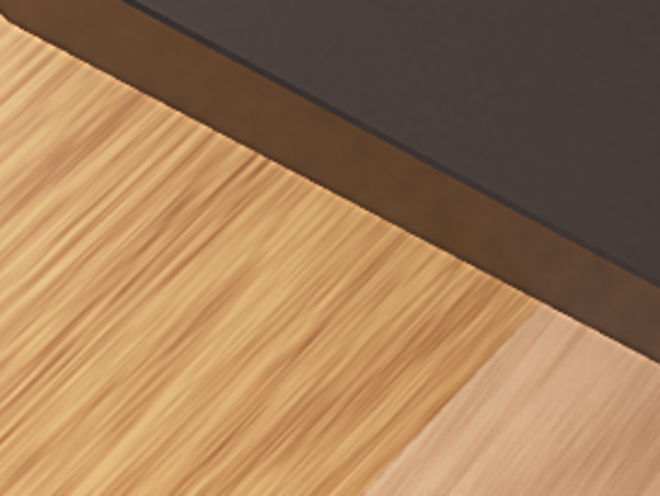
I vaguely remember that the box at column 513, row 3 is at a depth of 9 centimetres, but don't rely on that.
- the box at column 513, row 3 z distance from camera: 12.1 centimetres
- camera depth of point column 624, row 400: 21.3 centimetres
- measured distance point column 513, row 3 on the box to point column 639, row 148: 2.7 centimetres
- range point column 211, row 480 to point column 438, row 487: 5.1 centimetres
